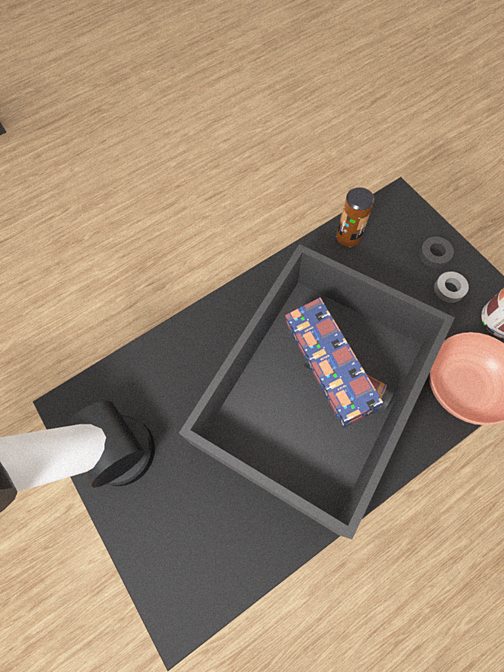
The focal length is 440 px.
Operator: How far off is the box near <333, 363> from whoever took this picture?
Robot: 72.5cm
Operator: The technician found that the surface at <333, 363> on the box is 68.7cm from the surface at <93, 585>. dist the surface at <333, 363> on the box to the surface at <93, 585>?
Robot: 68.7cm
